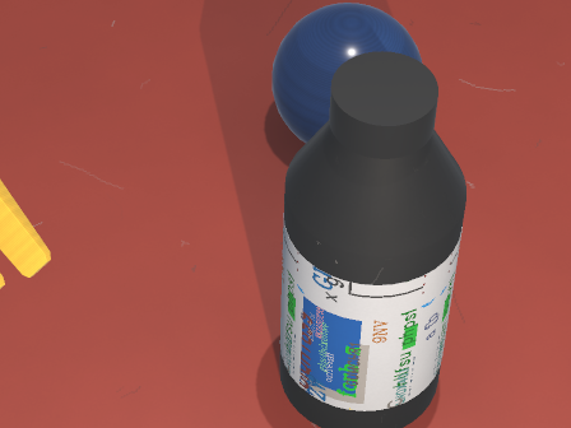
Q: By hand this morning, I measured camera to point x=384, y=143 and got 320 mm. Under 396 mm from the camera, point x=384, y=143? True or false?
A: True
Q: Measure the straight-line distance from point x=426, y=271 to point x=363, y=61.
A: About 47 mm
